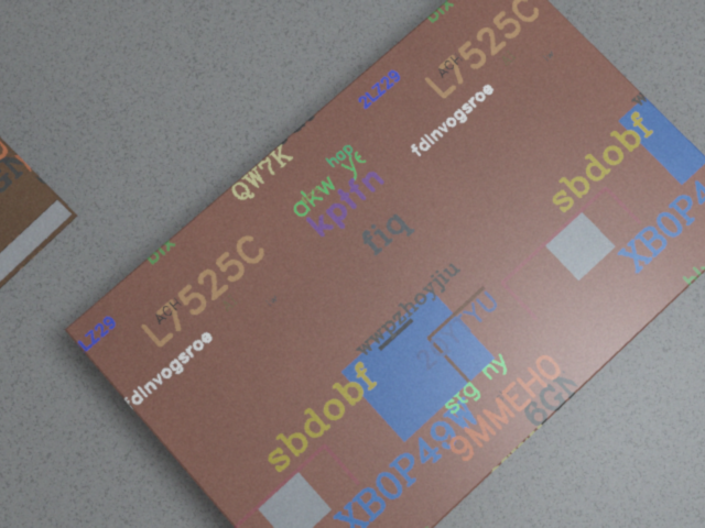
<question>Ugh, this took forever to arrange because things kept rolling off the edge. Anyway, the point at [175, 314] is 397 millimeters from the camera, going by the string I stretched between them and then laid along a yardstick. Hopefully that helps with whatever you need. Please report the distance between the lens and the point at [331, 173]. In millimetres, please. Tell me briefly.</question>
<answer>406 millimeters from the camera.</answer>
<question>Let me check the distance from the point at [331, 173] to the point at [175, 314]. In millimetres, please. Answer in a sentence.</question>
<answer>I get 82 millimeters.</answer>
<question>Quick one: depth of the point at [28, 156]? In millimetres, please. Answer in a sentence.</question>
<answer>The depth is 437 millimeters.</answer>
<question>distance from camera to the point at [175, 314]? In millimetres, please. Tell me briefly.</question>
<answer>397 millimeters, going by the figure you gave.</answer>
